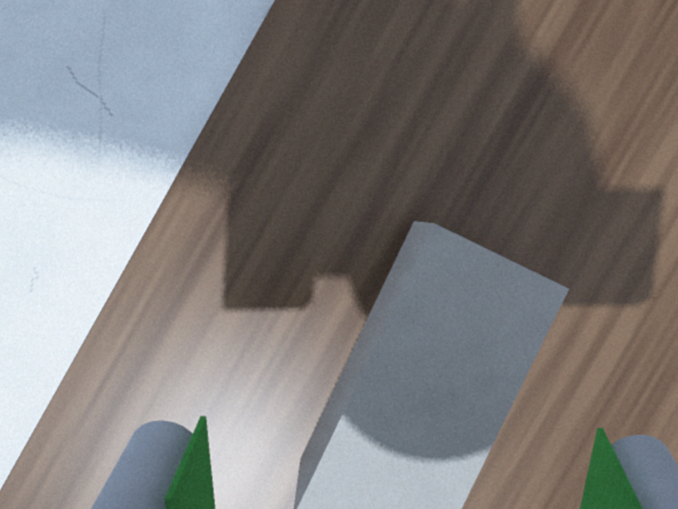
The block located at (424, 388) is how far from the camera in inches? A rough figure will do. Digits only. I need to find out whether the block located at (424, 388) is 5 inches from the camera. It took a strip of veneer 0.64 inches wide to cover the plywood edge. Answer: 6
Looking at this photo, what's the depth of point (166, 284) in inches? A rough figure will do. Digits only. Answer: 7
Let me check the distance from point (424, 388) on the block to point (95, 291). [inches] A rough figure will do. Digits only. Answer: 4
